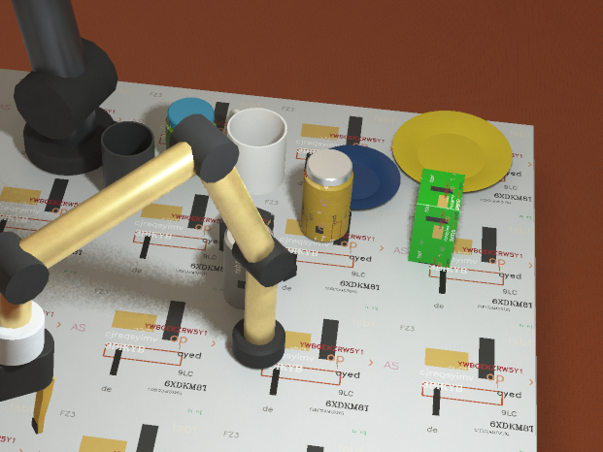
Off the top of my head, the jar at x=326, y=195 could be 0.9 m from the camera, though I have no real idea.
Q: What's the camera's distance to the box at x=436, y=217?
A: 2 m
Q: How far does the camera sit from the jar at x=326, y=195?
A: 2 m
